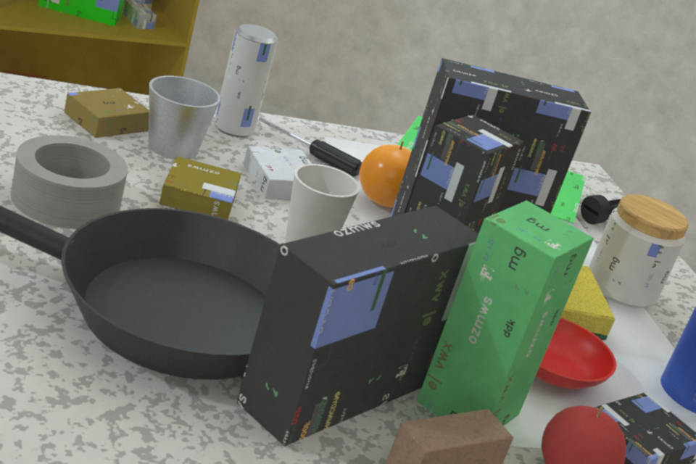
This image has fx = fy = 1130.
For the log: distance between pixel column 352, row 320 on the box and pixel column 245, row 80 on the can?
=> ~56.6 centimeters
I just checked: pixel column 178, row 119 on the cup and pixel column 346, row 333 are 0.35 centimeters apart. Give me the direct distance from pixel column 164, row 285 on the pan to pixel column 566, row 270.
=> ~38.2 centimeters
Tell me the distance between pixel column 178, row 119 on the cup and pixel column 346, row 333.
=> Roughly 48.2 centimeters. The 0.35 centimeters figure must have the wrong number or unit.
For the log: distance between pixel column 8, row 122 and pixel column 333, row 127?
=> ~44.2 centimeters
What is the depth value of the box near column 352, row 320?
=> ~89.9 centimeters
